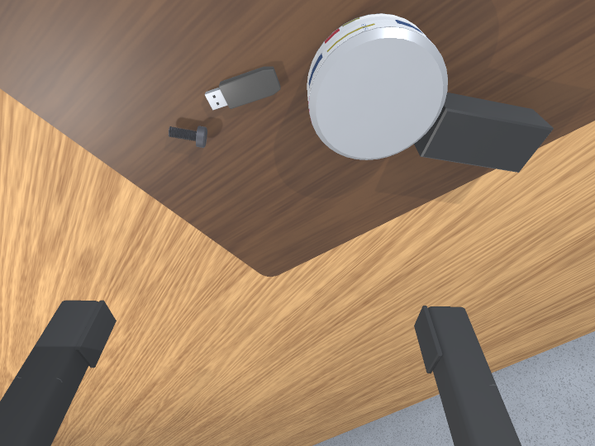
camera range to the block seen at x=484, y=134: 23.3 cm
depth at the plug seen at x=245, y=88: 23 cm
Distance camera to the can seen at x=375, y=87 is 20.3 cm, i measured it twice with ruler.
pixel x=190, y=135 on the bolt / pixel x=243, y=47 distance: 7.1 cm
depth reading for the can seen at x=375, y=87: 20.3 cm
